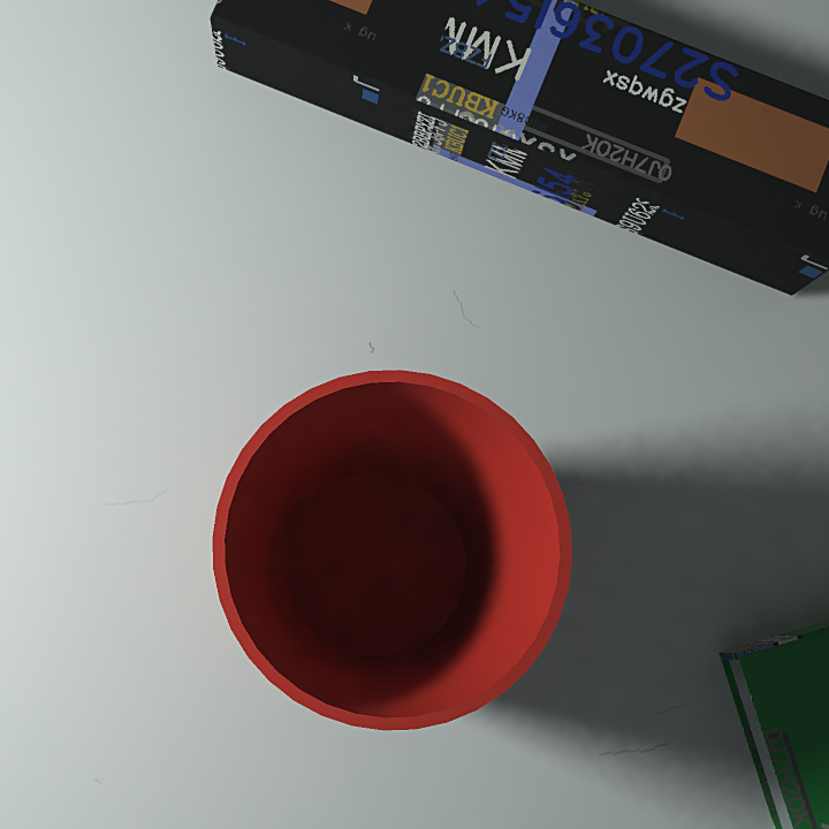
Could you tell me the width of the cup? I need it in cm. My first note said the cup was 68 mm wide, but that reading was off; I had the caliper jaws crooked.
8.7 cm.
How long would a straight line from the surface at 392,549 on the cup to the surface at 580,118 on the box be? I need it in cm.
14 cm.
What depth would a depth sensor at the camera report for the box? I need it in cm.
45.1 cm.
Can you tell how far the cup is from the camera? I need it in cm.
47.1 cm.
